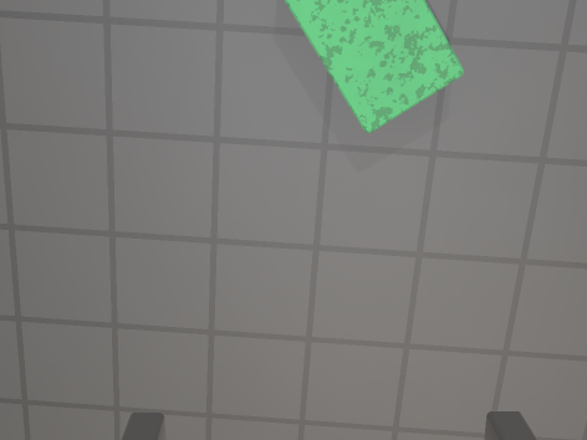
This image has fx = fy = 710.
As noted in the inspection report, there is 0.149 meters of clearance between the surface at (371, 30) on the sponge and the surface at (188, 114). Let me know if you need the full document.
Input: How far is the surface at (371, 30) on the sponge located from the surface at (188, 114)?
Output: 0.149 meters
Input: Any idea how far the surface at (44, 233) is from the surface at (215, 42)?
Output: about 0.205 meters
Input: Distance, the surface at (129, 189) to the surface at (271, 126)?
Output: about 0.121 meters
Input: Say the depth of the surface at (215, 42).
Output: about 0.513 meters
